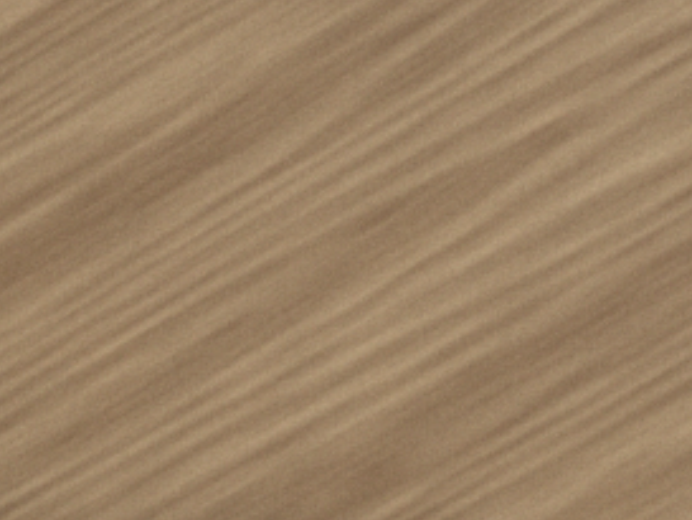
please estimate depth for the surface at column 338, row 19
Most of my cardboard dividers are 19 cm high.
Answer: about 19.4 cm
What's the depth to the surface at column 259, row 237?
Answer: about 17.8 cm
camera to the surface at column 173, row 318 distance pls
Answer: about 17.5 cm
